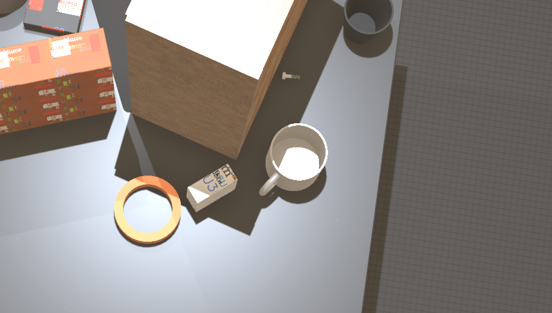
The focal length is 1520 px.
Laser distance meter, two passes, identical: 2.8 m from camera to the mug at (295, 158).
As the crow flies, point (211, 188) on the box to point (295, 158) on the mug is 0.2 m.
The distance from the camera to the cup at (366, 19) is 2.86 m.
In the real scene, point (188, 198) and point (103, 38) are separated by 0.41 m, point to point.
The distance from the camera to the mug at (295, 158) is 2.8 m.
